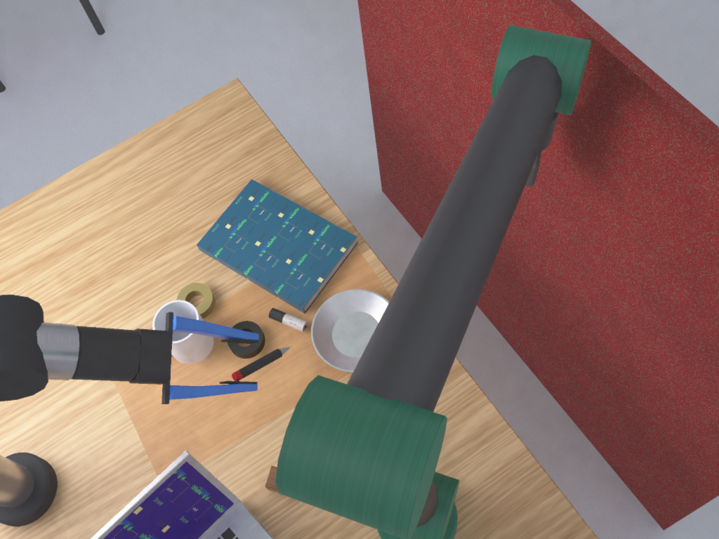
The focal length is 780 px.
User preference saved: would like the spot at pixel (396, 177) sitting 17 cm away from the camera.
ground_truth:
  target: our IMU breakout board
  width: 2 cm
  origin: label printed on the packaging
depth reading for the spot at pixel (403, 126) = 179 cm
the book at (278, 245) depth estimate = 135 cm
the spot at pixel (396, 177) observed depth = 206 cm
